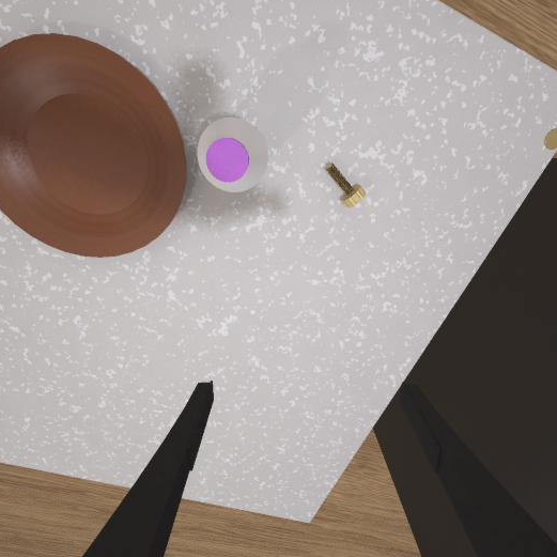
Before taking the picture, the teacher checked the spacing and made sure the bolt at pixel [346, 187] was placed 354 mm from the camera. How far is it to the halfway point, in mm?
That comes to 177 mm.
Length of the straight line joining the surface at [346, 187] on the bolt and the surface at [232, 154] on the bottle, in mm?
I get 179 mm.
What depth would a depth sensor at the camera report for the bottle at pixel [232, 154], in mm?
209 mm from the camera.
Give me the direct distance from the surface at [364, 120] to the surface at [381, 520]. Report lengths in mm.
1982 mm
